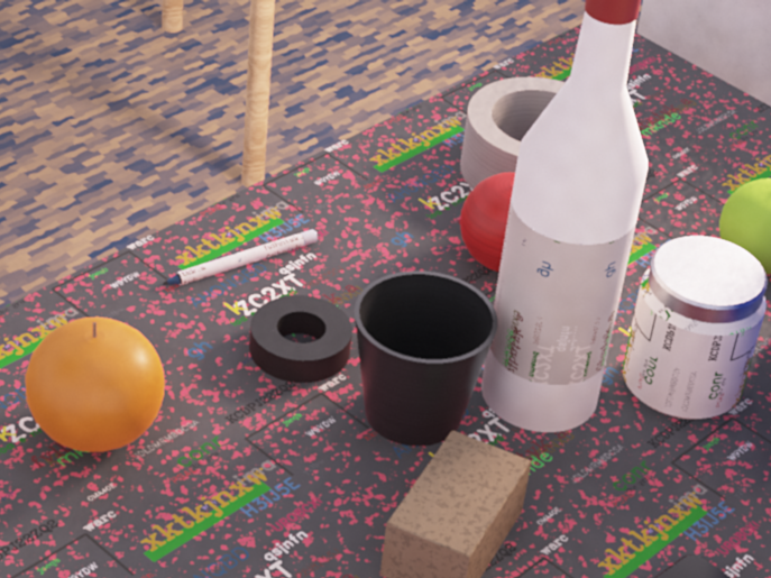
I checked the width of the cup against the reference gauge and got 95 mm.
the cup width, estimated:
95 mm
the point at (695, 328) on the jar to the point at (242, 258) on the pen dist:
384 mm
